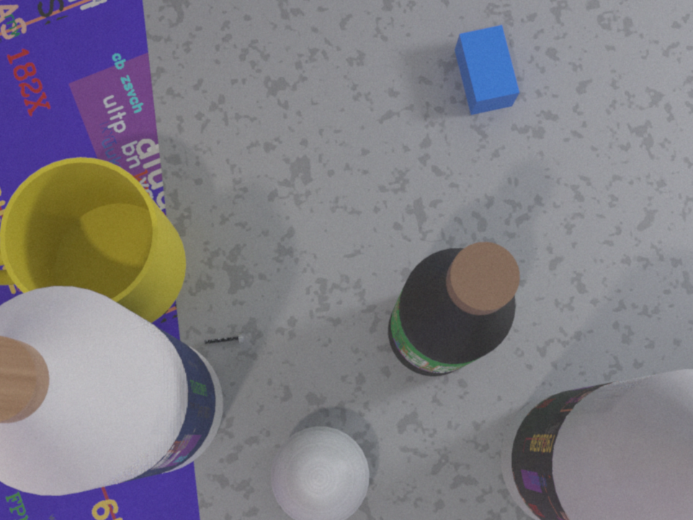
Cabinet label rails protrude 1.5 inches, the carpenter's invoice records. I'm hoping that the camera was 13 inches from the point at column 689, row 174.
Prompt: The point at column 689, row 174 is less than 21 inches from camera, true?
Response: no

